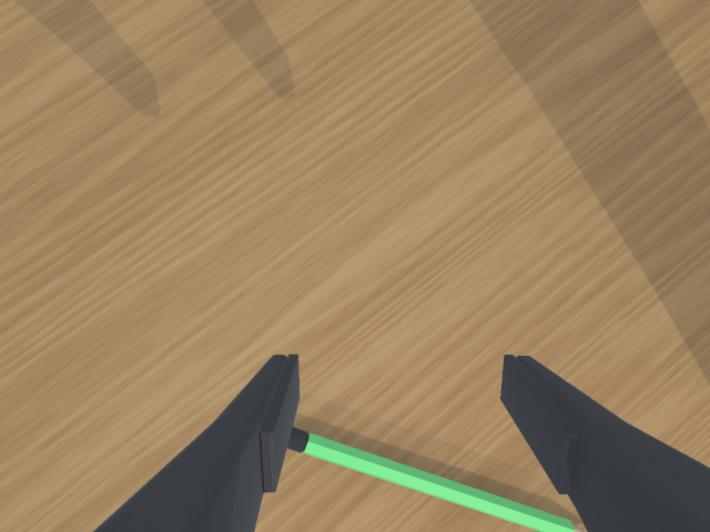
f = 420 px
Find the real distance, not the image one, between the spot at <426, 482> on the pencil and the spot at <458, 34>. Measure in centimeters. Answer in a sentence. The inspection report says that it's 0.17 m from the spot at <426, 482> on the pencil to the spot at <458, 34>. It comes to 17 cm.
